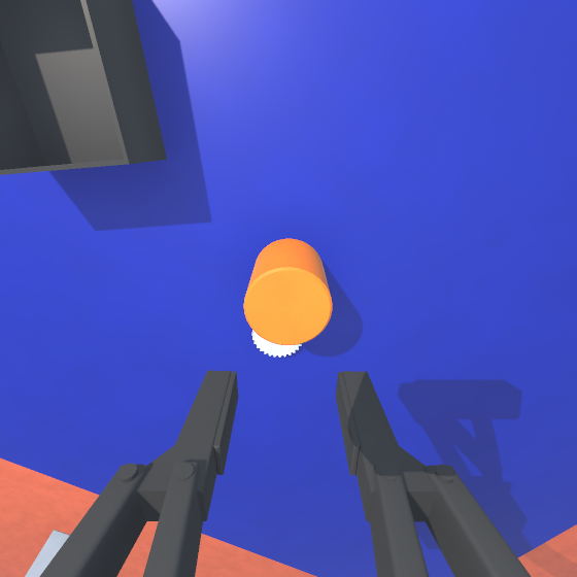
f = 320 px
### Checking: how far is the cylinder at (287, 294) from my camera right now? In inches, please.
7.4 inches.

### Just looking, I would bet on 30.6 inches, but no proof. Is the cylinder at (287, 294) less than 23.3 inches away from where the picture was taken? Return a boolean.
True

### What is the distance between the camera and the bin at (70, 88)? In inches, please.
7.8 inches.

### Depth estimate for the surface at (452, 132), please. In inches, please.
8.2 inches.

